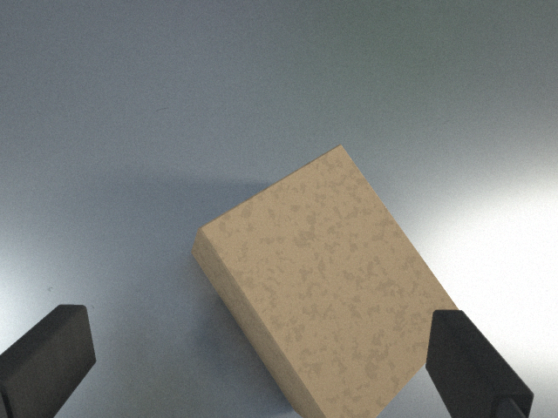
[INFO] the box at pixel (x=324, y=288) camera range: 14 centimeters
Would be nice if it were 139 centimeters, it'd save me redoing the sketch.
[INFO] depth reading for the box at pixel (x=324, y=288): 14 centimeters
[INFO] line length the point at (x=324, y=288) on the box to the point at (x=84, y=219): 13 centimeters
